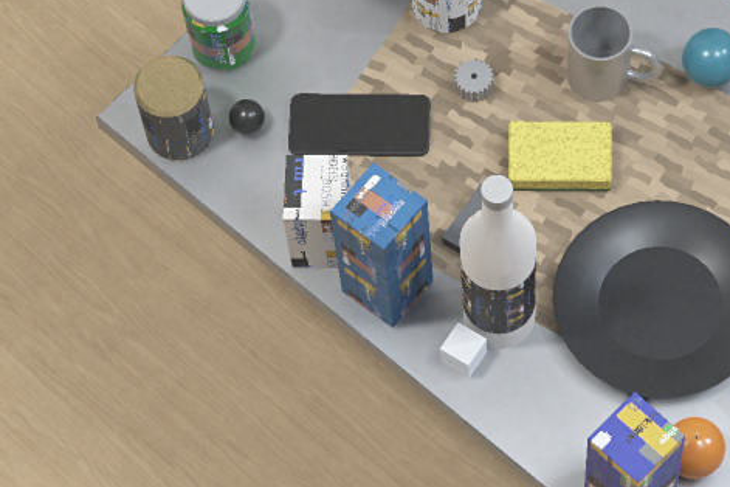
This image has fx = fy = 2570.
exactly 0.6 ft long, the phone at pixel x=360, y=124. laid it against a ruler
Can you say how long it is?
0.6 ft
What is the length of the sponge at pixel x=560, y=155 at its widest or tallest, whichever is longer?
0.4 ft
